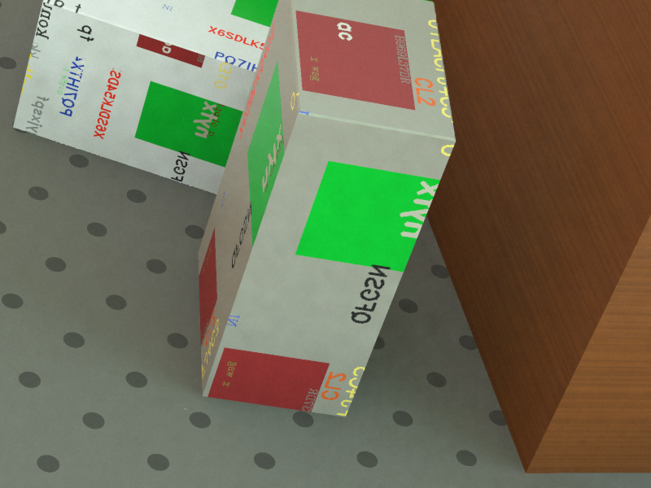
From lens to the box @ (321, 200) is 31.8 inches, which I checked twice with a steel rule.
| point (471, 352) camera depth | 36.6 inches |
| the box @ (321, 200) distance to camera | 31.8 inches |
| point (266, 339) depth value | 33.5 inches |
